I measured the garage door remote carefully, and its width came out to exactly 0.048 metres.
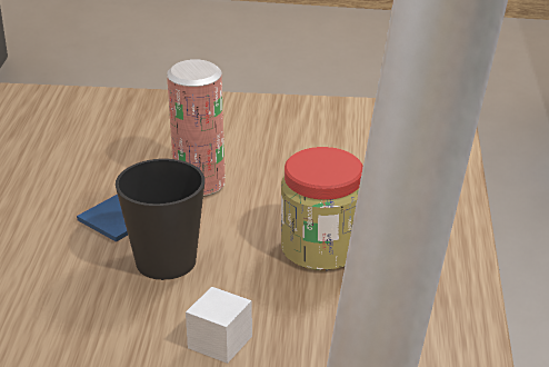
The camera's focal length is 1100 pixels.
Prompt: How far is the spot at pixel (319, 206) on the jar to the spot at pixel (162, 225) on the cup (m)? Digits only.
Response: 0.14

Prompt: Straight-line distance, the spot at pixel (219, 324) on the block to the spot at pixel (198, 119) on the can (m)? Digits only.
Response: 0.26

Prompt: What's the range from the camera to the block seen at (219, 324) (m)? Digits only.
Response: 0.91

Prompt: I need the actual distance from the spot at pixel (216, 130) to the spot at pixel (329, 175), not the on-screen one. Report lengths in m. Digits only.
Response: 0.16

